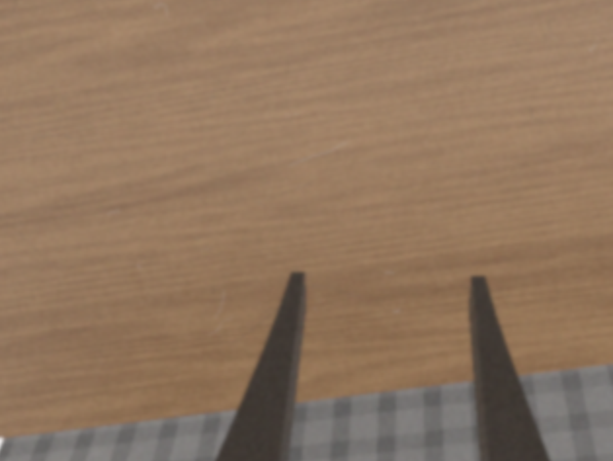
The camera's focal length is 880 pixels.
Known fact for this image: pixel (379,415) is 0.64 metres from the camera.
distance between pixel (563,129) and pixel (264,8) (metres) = 0.09
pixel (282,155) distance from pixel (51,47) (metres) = 0.07
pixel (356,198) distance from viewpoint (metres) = 0.26
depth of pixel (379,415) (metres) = 0.64
